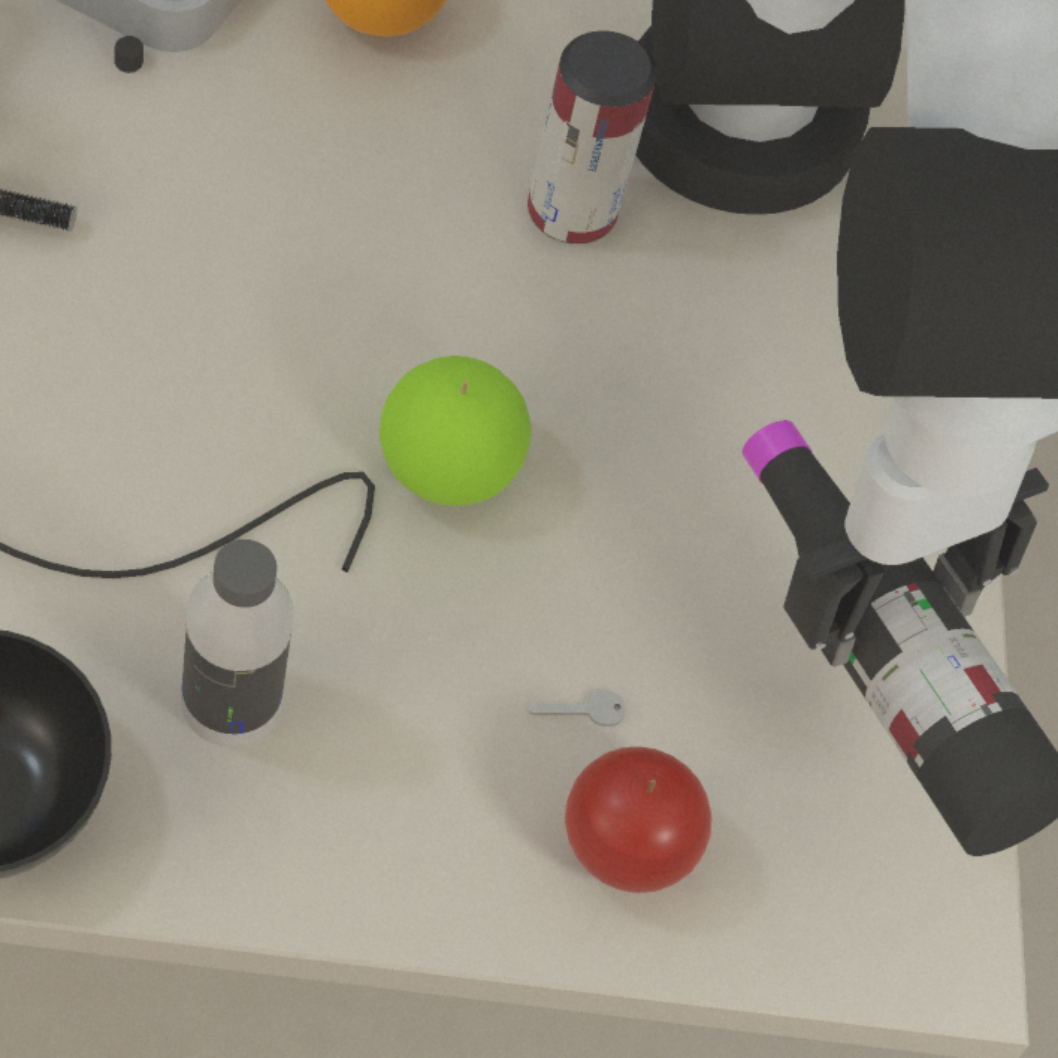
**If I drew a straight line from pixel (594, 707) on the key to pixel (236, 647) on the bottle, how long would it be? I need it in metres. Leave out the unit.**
0.22

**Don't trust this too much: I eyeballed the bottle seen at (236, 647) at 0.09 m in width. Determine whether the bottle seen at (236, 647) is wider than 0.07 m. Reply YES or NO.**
NO.

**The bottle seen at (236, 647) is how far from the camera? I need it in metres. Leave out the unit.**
1.33

